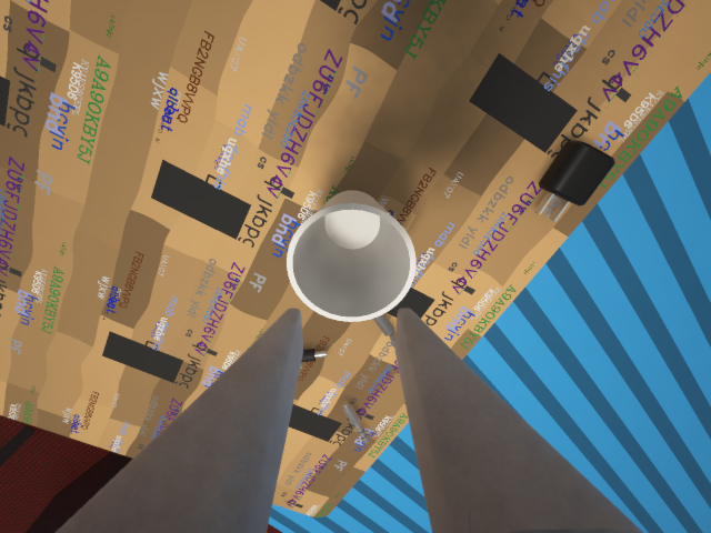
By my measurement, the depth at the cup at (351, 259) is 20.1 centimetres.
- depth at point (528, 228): 21 centimetres
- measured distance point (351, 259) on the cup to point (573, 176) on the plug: 13 centimetres
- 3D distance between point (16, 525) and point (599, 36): 214.7 centimetres
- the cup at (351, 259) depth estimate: 20.1 centimetres
